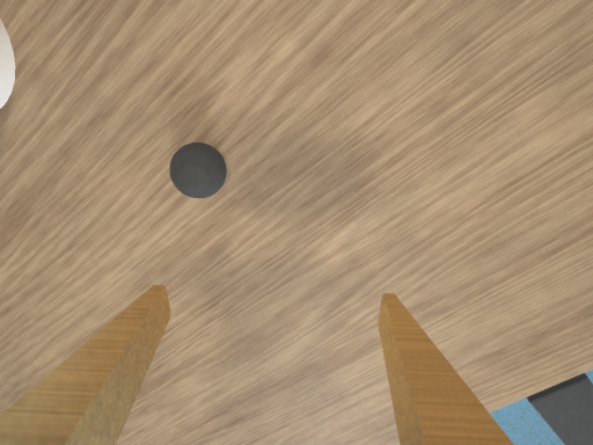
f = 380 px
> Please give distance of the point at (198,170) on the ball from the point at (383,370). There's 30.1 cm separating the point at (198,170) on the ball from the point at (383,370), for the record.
30.1 cm.
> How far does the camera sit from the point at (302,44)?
25.2 cm.
